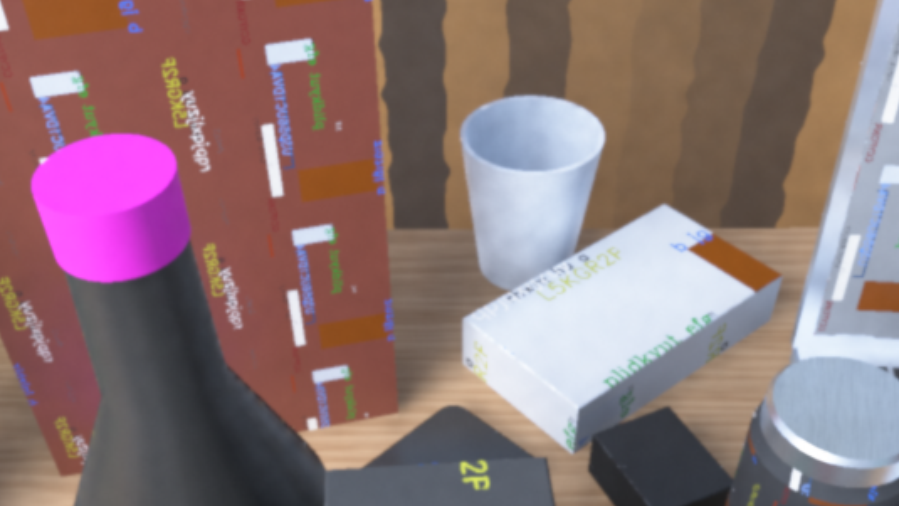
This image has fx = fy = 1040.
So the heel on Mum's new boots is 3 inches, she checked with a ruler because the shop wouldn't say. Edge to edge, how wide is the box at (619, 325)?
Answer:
Approximately 3.9 inches
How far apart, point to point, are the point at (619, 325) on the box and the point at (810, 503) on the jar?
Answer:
Approximately 8.1 inches
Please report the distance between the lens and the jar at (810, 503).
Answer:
Approximately 15.1 inches
